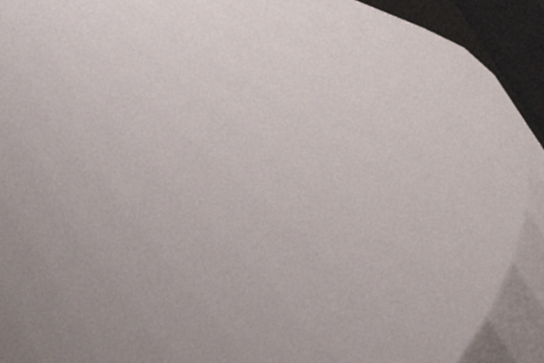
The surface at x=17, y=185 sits 46.7 cm from the camera.
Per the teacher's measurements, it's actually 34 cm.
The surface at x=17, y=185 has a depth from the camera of 34 cm.
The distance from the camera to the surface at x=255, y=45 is 34.9 cm.
